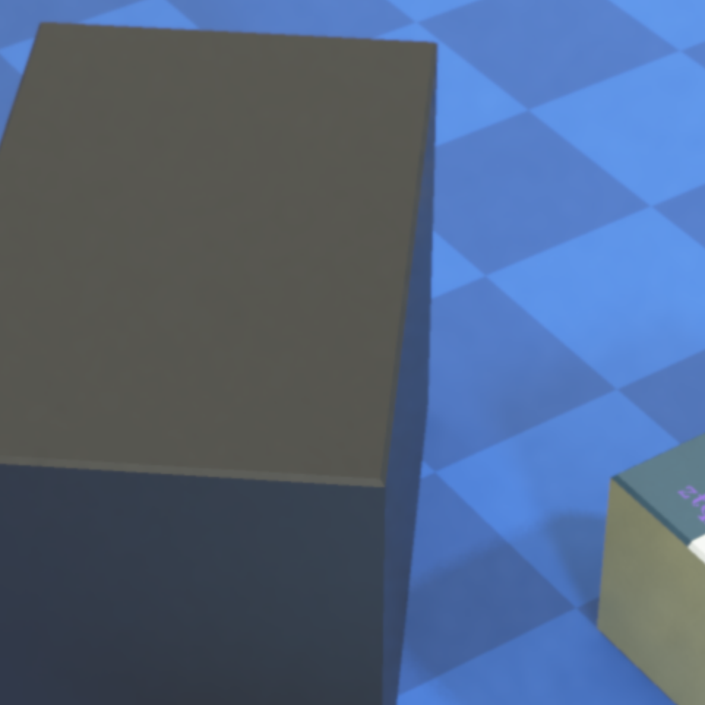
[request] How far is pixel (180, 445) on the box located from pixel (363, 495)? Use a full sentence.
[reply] The vector from pixel (180, 445) on the box to pixel (363, 495) has a length of 1.1 inches.
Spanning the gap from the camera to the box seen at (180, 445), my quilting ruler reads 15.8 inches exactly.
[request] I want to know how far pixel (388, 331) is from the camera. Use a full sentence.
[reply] The scene depth at pixel (388, 331) is 16.6 inches.
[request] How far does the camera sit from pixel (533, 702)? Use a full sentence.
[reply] Along the camera's viewing axis, pixel (533, 702) is 18.9 inches out.
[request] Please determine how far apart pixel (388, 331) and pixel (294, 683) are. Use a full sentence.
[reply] The distance from pixel (388, 331) to pixel (294, 683) is 2.3 inches.
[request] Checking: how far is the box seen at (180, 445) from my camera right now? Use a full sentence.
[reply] In camera coordinates, the box seen at (180, 445) has a depth of 15.8 inches.
